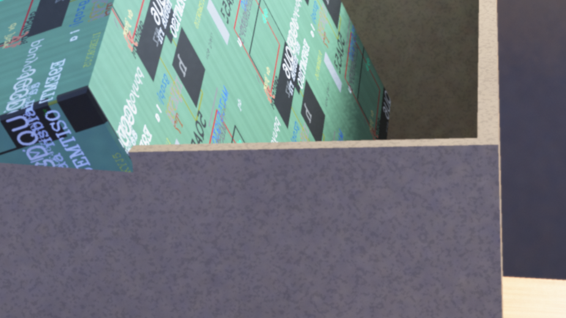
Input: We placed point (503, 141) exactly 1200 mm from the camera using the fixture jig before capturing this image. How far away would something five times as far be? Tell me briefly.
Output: That comes to 6000 mm.
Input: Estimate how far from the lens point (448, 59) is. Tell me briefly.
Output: 858 mm from the camera.
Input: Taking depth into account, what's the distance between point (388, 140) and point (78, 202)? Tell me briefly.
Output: I get 83 mm.
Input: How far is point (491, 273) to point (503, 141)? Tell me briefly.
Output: 647 mm
